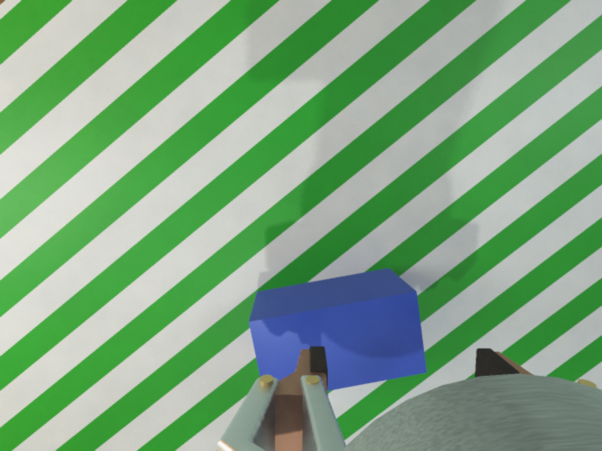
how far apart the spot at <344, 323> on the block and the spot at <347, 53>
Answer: Looks like 15 cm.
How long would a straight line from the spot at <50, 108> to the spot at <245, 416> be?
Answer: 19.8 cm or so.
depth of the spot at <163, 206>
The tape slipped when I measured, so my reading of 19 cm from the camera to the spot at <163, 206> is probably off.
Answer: Its depth is about 19.1 cm.
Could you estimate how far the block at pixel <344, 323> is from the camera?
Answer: 15.9 cm, roughly.
